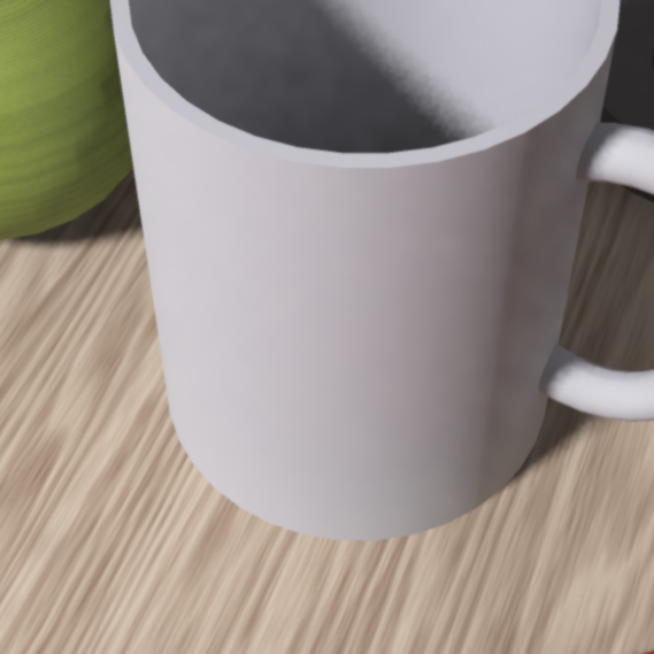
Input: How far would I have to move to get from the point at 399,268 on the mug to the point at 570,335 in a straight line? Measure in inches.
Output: It comes to 4.3 in.
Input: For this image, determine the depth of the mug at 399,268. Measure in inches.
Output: Maybe 9.6 in.
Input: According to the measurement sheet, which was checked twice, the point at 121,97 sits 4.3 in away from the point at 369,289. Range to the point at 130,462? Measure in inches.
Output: 13.5 in.
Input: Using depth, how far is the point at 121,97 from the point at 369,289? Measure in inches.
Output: 4.3 in
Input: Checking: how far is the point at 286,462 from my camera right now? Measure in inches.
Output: The camera is 12.3 in from the point at 286,462.
